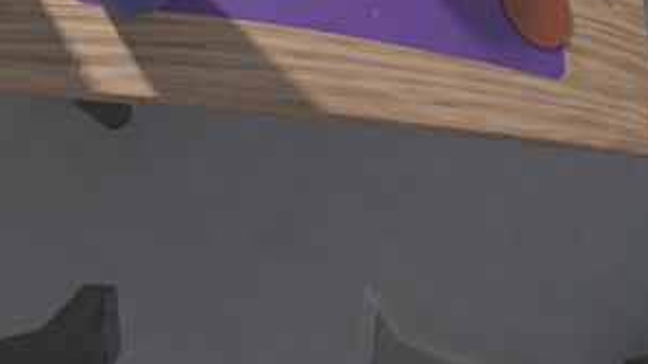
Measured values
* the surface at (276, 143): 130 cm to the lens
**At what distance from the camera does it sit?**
130 cm.

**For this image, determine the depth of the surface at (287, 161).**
130.7 cm.

